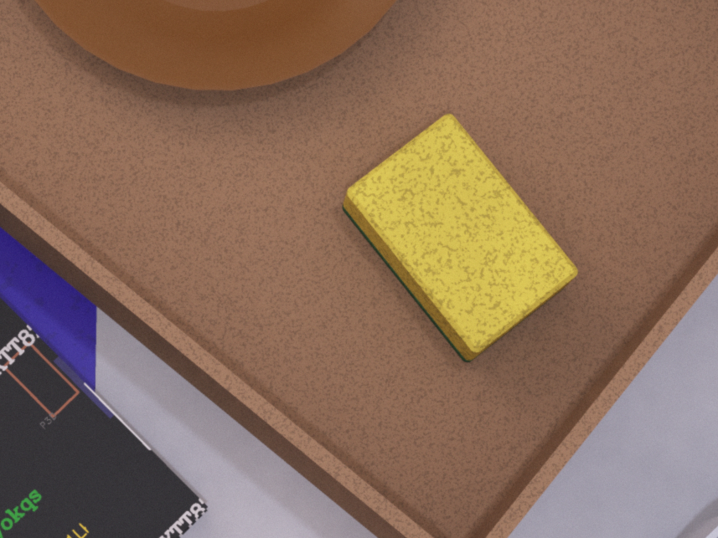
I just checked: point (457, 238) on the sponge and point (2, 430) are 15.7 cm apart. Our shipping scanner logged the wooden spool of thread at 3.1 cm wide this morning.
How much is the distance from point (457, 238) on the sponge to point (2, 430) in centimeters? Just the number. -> 15.7
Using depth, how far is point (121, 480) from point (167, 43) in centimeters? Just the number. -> 14.5
